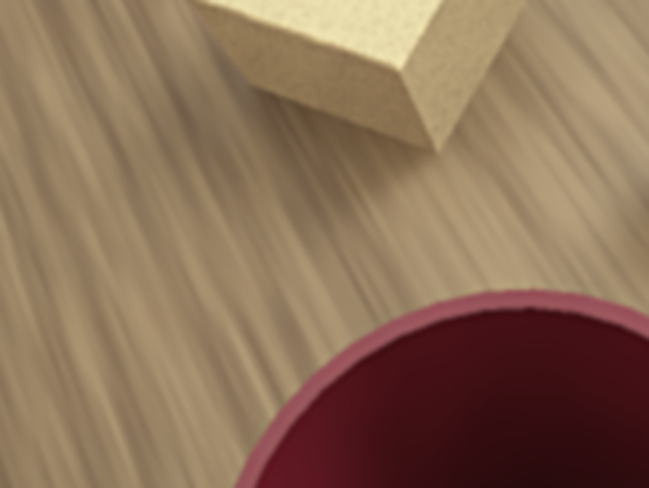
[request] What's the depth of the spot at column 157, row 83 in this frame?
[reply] Depth: 322 millimeters.
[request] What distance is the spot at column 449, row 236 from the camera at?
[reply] Estimated at 267 millimeters.
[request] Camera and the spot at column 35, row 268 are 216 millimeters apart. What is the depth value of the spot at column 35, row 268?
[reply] The depth is 216 millimeters.
